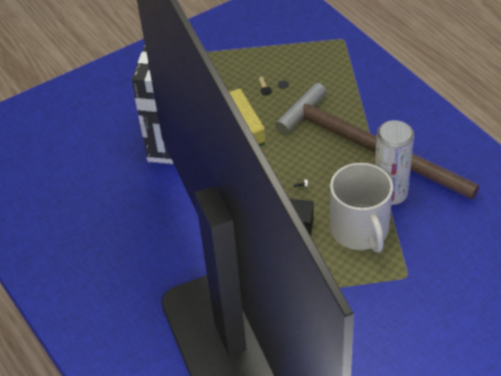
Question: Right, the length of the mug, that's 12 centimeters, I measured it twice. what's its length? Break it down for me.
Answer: Physical size = 12.0 cm (from the question)
So the length is 12.0 cm.
